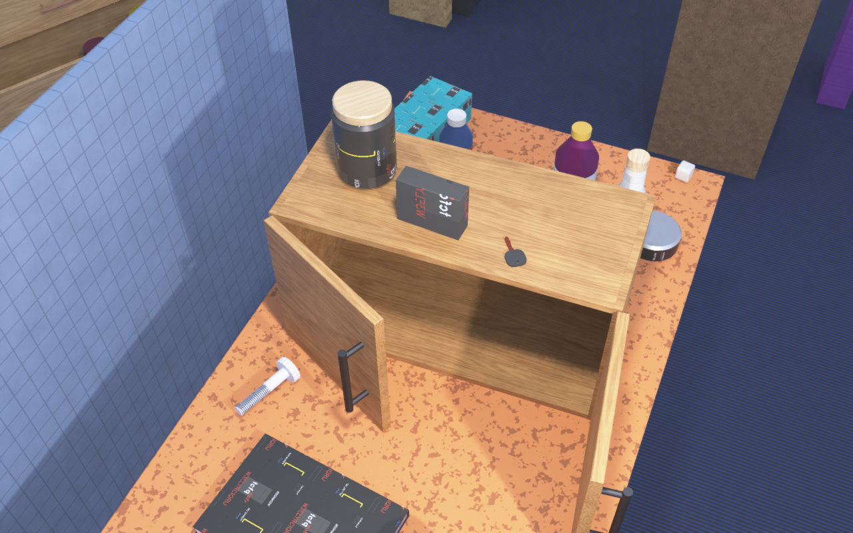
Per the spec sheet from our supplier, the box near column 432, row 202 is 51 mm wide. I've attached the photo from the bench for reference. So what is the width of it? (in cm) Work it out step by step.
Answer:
Real size = 5.1 cm (as stated)
So the width is 5.1 cm.
